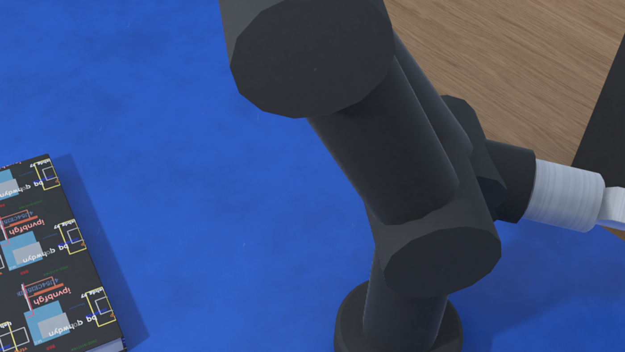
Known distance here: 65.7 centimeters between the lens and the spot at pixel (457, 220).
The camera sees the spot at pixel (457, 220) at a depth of 65.7 centimeters.
